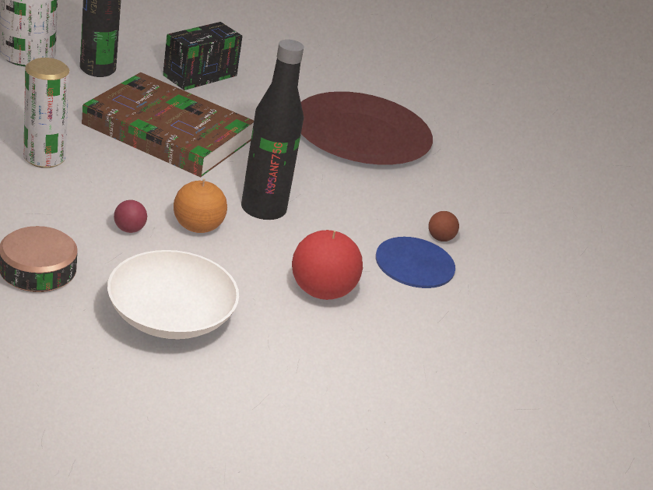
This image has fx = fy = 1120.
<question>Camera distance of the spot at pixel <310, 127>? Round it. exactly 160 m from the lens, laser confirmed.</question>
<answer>I think there's been a mix-up: it looks like 163 centimeters, not 160 m.</answer>
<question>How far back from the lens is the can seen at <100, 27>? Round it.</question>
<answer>161 centimeters</answer>
